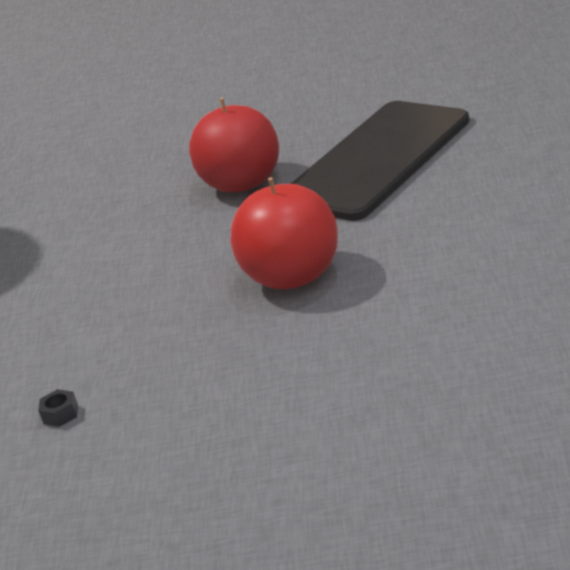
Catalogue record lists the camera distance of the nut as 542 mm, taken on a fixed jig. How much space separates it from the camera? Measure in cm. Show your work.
Depth = 54.2 cm (given)
There's nothing to calculate: the depth is 54.2 cm.
